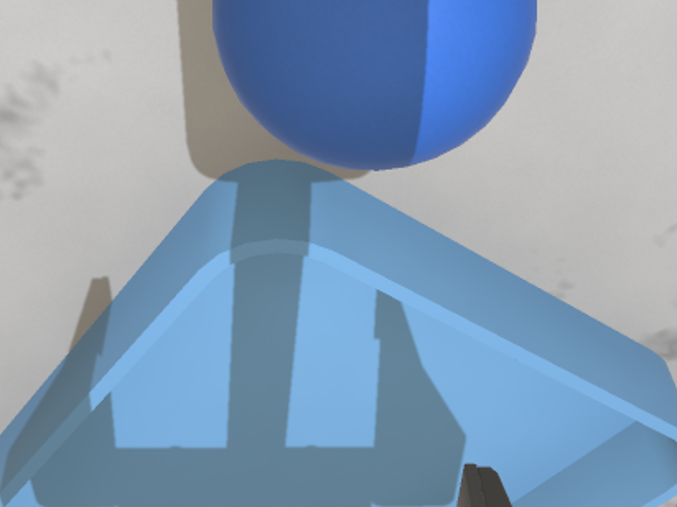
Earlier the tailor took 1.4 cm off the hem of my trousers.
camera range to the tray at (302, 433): 29.1 cm.
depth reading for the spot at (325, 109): 14.6 cm.
